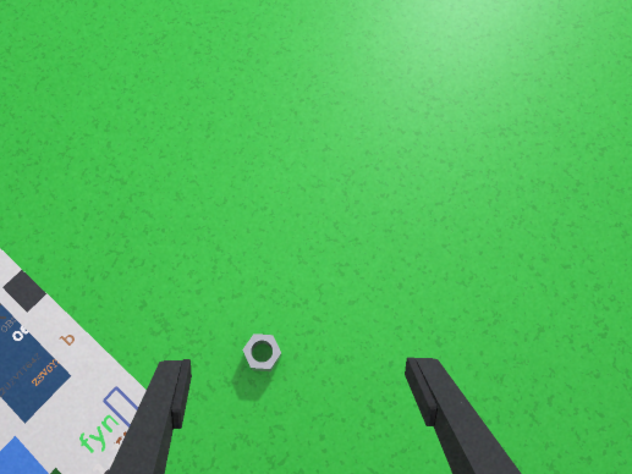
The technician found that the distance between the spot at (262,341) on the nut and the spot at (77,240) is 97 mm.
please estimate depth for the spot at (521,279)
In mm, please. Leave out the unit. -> 225
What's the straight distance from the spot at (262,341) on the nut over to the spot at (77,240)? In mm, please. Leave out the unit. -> 97
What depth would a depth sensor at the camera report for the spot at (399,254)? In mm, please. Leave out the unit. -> 226
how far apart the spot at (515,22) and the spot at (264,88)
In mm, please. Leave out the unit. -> 141
